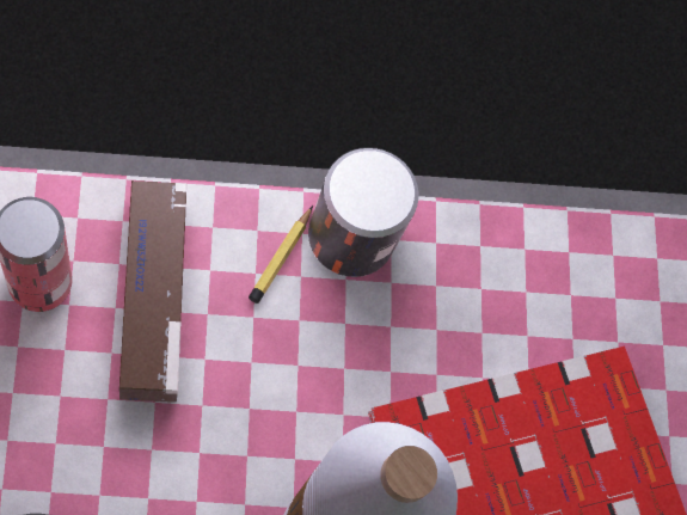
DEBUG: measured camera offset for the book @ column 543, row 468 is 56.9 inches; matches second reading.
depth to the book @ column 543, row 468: 56.9 inches
